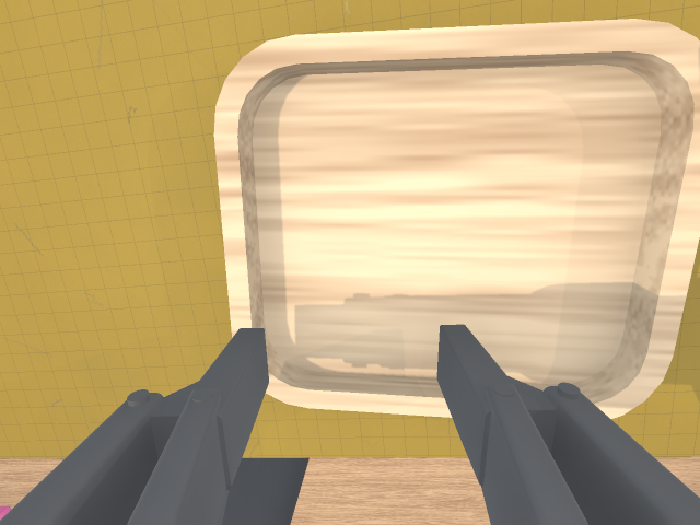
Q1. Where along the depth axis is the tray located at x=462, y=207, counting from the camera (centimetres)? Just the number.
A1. 12.7

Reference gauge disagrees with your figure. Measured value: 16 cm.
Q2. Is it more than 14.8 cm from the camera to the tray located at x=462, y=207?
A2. yep

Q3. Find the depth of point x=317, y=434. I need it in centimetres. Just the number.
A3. 20.1

